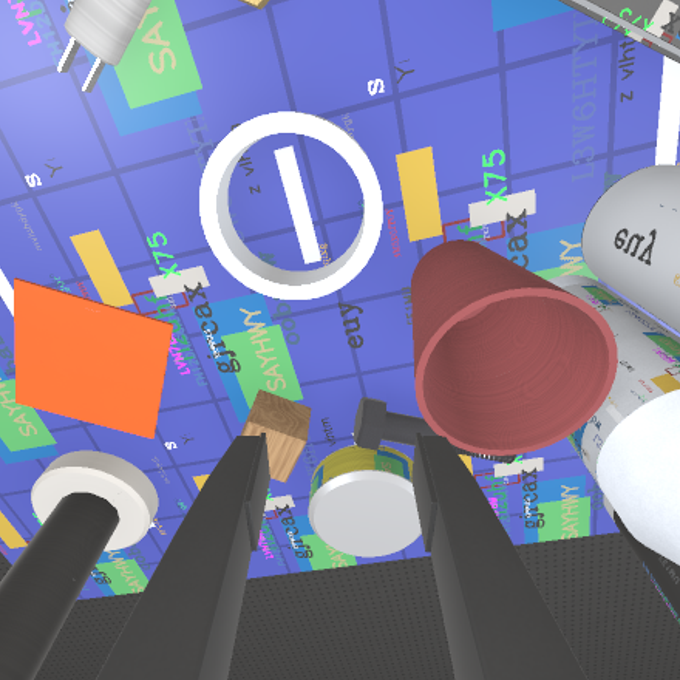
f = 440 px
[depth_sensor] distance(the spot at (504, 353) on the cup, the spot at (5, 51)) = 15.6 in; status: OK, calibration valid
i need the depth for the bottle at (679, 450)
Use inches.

7.8 in

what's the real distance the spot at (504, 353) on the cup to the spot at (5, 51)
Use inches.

15.6 in

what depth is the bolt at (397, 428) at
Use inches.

15.4 in

